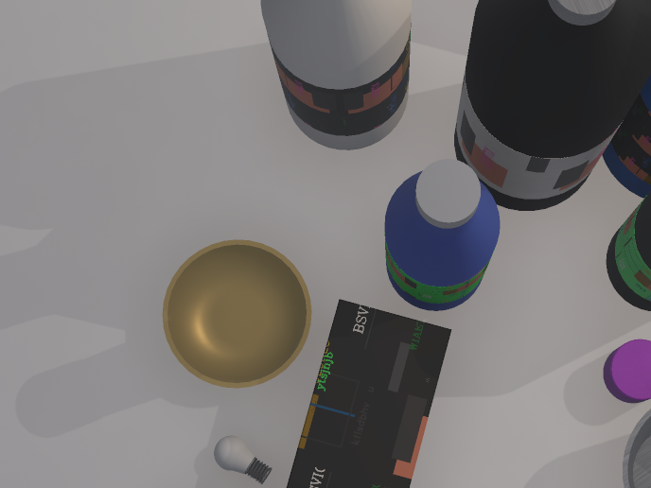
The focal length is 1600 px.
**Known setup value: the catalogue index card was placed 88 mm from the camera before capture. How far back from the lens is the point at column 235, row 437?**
942 mm

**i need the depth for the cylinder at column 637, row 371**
917 mm

